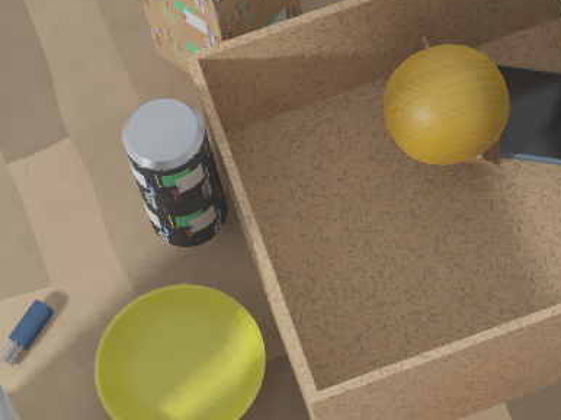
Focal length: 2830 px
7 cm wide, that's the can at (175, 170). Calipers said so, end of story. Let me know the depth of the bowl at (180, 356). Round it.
252 cm
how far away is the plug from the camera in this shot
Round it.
252 cm
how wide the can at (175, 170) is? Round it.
7 cm
